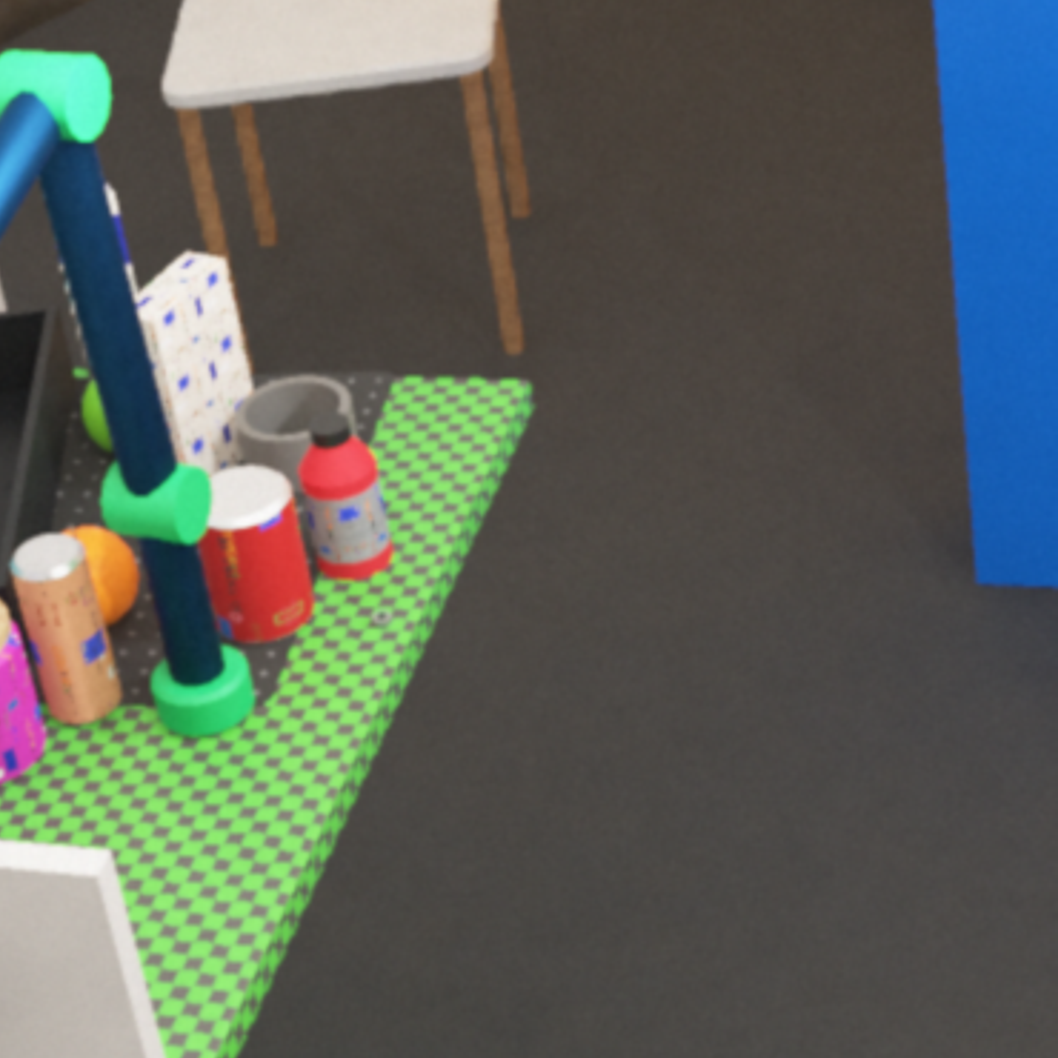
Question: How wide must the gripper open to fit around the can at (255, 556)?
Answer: 0.07 meters

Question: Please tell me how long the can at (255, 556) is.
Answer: 0.13 meters

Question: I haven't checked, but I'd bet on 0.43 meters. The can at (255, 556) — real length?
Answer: 0.13 meters

